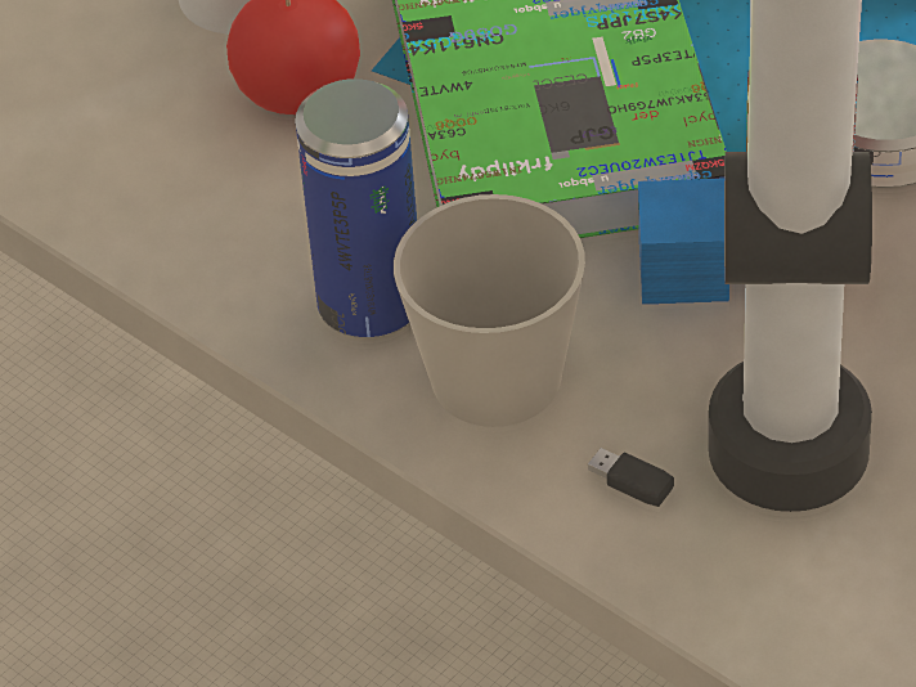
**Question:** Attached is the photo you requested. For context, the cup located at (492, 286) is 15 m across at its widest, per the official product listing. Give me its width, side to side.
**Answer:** Roughly 0.09 m. The 15 m figure must have the wrong number or unit.

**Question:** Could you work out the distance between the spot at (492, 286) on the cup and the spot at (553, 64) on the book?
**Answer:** Estimated: 0.16 m.

